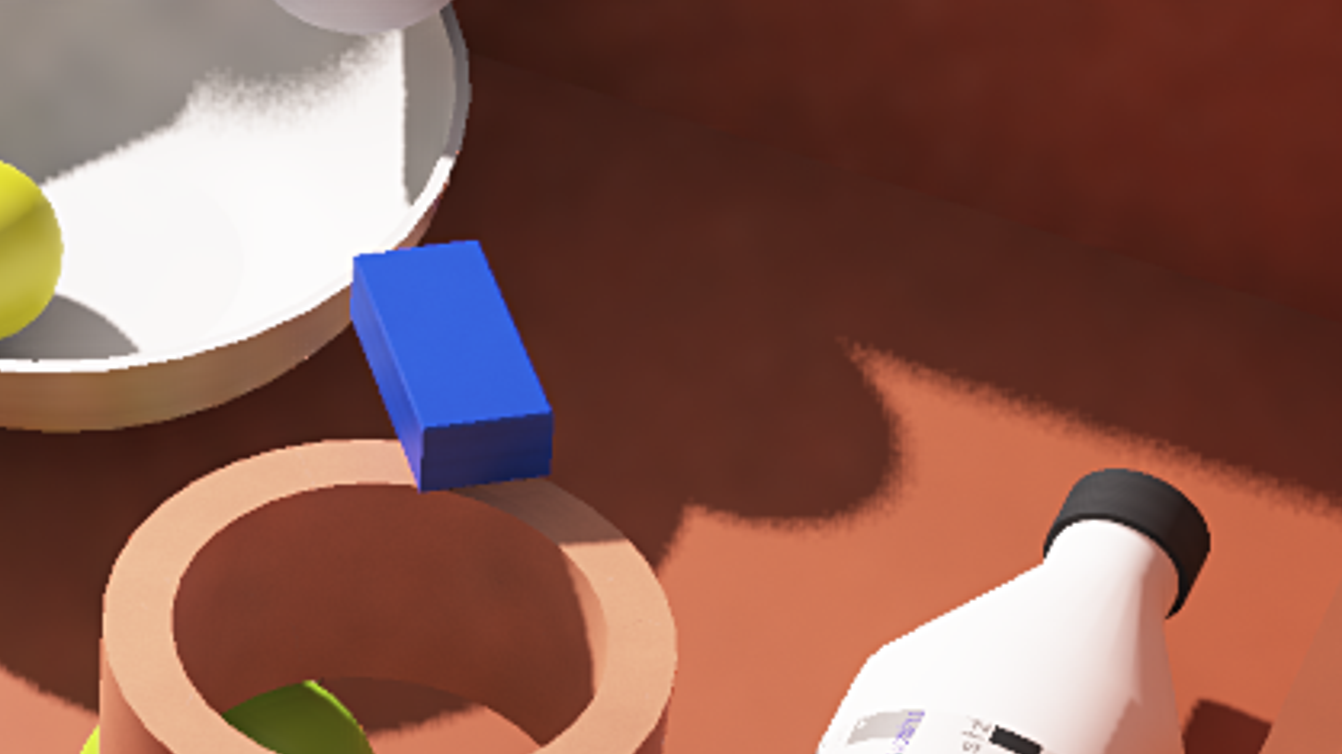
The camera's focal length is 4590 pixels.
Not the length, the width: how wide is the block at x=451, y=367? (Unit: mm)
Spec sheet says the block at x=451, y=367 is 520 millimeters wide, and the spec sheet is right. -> It looks closer to 26 millimeters, so I'd double-check that 520 millimeters.
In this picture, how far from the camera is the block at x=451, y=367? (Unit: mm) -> 823 millimeters.
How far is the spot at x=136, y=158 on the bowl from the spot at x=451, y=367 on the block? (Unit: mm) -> 221 millimeters.
